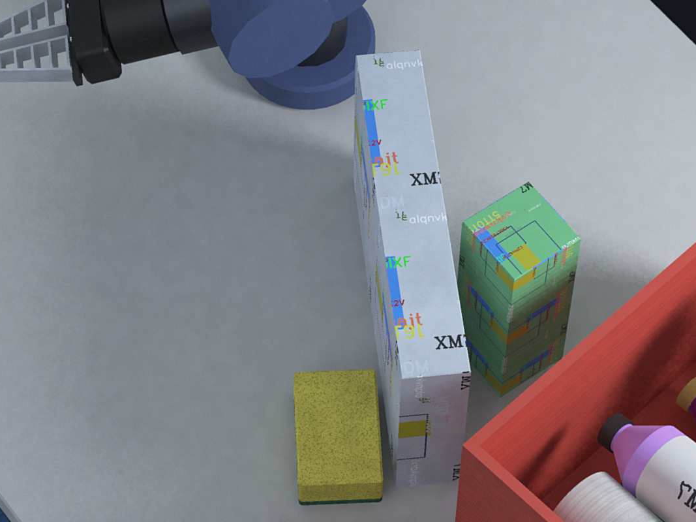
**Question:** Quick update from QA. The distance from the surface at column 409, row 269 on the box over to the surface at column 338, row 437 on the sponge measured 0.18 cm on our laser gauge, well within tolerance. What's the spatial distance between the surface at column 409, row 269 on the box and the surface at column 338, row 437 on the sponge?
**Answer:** About 0.18 meters, going by the photo. Is 0.18 cm a typo?

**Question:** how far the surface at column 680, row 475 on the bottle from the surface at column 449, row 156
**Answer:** 0.49 meters

